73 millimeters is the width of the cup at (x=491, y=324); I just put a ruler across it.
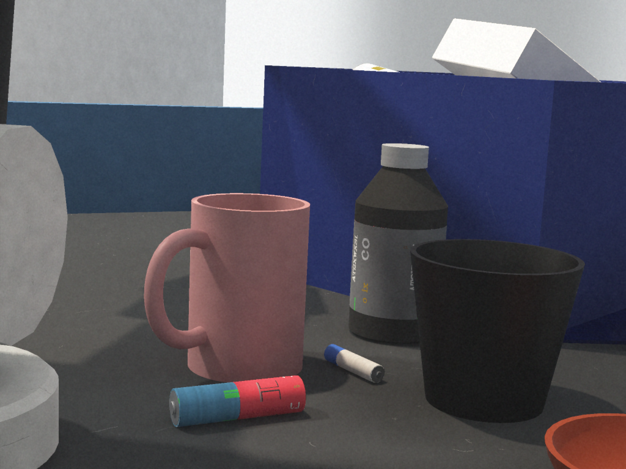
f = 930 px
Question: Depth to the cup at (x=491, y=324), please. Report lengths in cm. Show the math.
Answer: True span: about 7.3 cm, as given
Edge pixels: (417, 323), (563, 339)
Apparent span = sqrt((563 - 417)^2 + (339 - 323)^2) = 147 px
Distance from the camera = focal length * true span / apparent span = 930 * 7.3 / 147 = 46.2 cm
